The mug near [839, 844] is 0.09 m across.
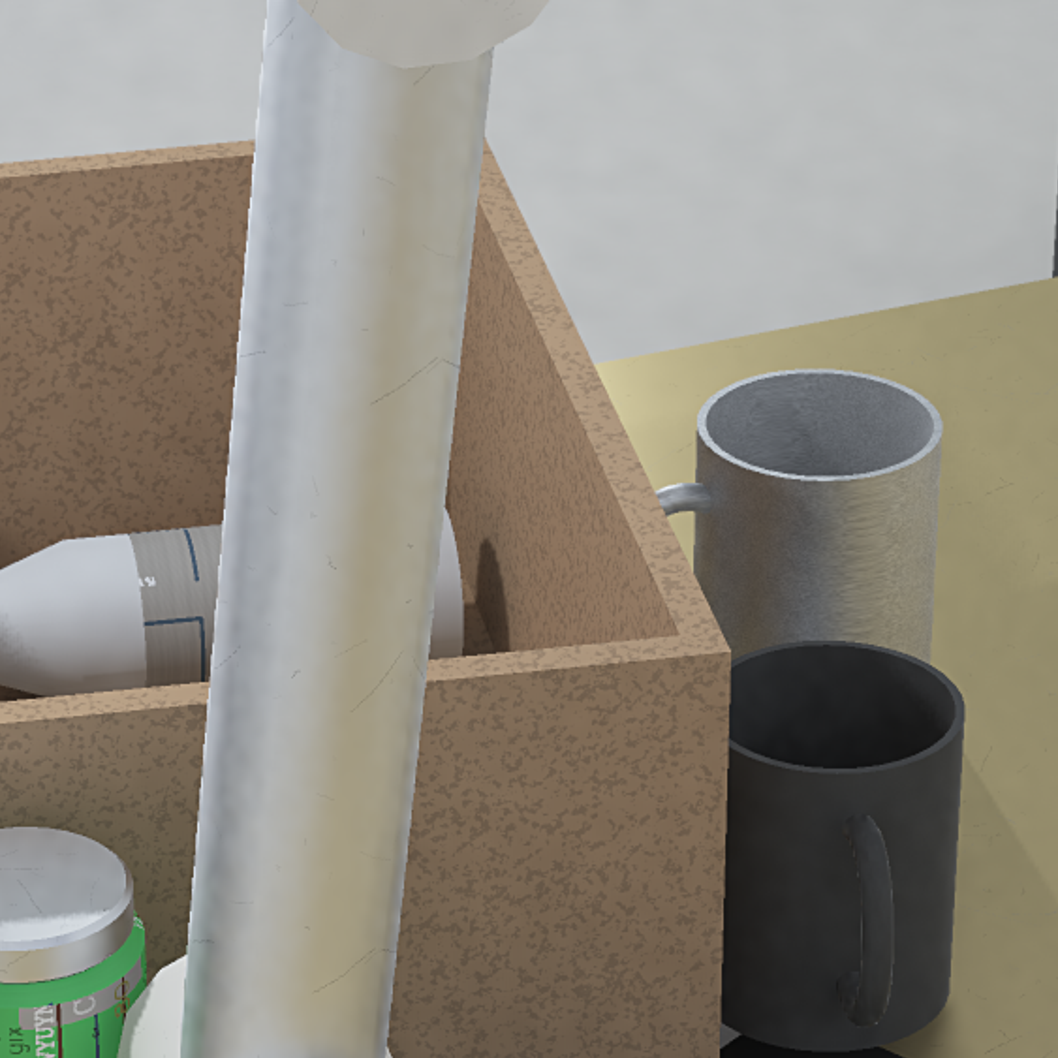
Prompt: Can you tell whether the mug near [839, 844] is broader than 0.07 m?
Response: yes

